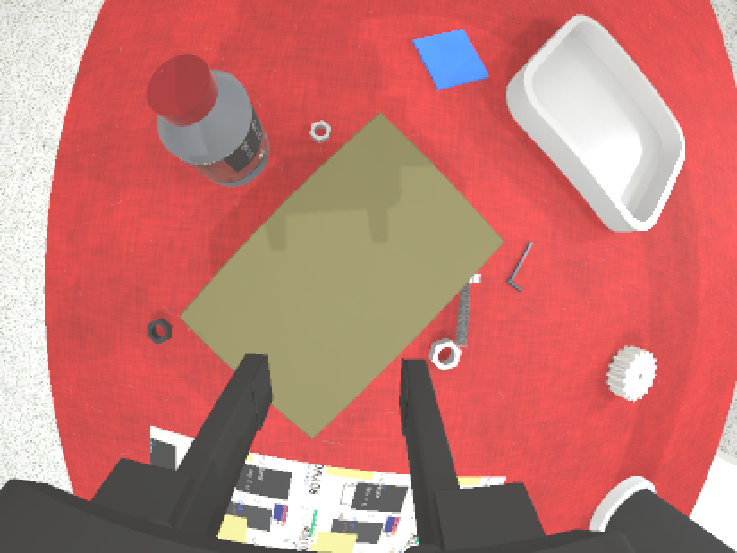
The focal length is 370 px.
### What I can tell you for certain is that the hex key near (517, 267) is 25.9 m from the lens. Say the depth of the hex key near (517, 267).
I think there's been a mix-up: it looks like 25.9 cm, not 25.9 m.

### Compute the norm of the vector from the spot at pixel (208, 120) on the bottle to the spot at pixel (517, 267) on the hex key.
22.5 cm

